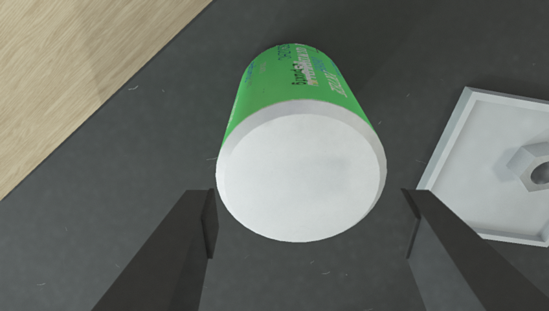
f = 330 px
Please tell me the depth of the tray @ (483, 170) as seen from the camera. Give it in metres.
0.262
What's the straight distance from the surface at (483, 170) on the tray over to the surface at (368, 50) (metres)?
0.14
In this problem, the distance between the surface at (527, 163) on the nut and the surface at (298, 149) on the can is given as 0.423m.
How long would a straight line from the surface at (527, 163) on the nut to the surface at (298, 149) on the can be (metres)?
0.423
